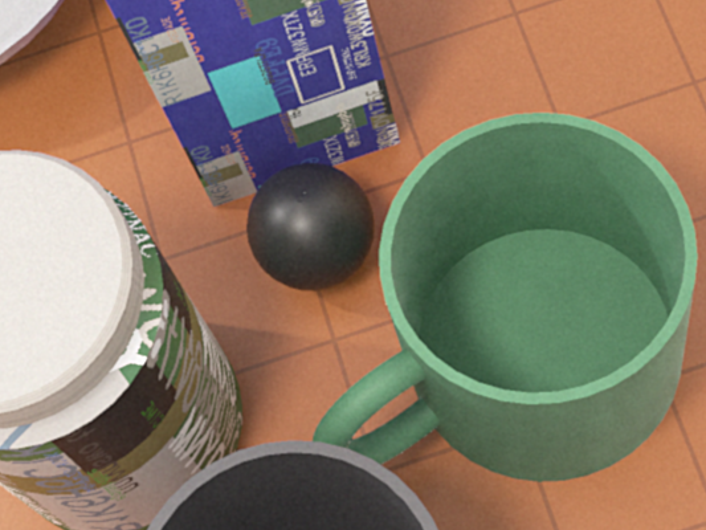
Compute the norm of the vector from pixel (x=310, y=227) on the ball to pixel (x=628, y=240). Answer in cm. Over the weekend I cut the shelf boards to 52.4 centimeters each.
Around 9.6 centimeters.

